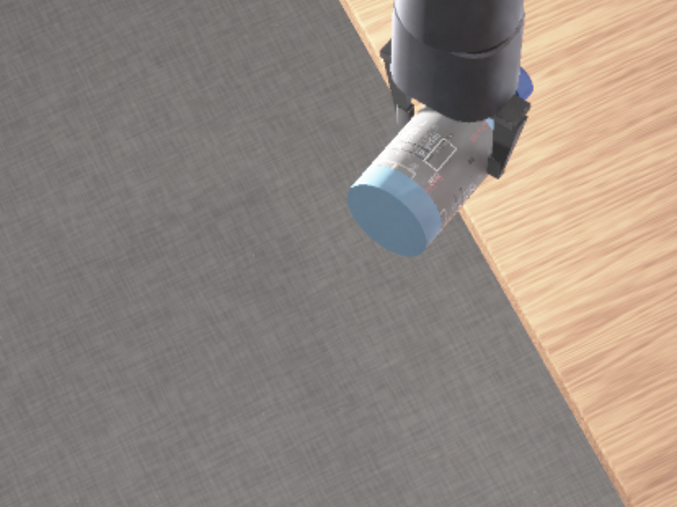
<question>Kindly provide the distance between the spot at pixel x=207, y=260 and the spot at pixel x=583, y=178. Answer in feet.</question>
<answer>roughly 3.4 feet</answer>
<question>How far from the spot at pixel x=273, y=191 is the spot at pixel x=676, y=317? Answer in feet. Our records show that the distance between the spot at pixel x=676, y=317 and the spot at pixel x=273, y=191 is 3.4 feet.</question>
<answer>3.4 feet</answer>
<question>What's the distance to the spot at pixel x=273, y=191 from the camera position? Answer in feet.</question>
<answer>roughly 8.5 feet</answer>
